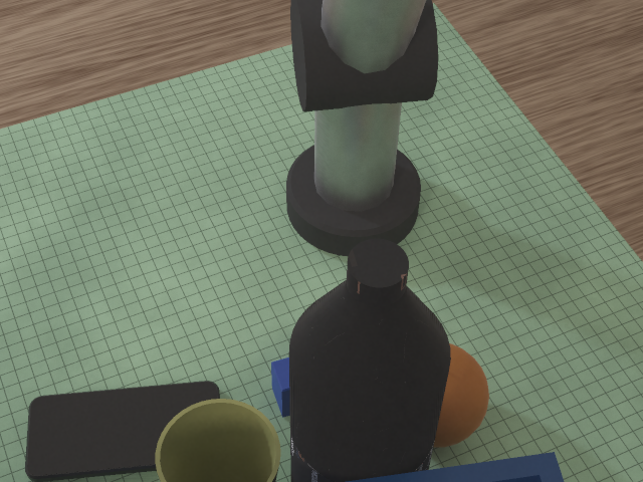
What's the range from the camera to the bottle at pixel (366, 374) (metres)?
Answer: 0.536 m
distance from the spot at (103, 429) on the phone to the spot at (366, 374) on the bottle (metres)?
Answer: 0.325 m
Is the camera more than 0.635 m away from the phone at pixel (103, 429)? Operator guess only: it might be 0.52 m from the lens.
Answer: yes
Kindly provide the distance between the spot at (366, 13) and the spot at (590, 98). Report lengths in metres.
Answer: 1.505 m
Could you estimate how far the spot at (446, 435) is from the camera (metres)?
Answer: 0.755 m
